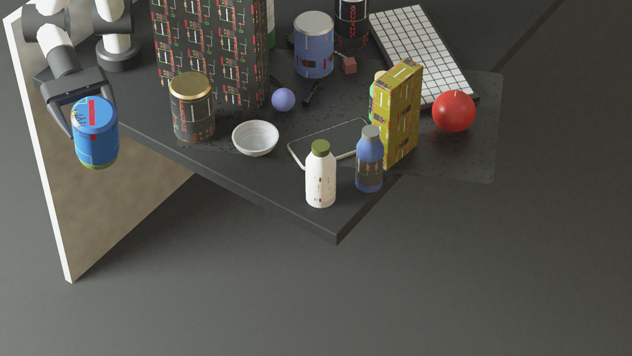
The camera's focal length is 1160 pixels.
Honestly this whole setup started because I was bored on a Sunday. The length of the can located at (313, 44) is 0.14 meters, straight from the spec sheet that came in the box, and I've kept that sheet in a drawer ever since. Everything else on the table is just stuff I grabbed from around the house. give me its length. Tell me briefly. It's 0.14 meters long.
